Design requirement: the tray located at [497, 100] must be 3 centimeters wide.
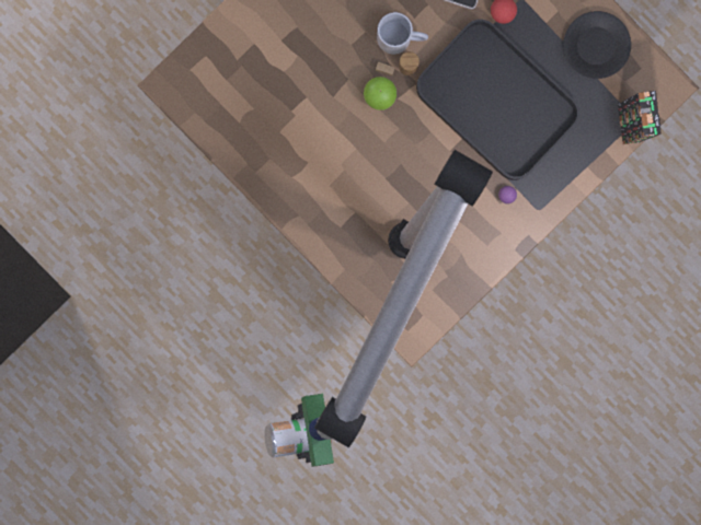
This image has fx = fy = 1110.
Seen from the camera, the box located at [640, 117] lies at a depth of 226 centimeters.
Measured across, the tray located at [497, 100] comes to 32 centimeters.
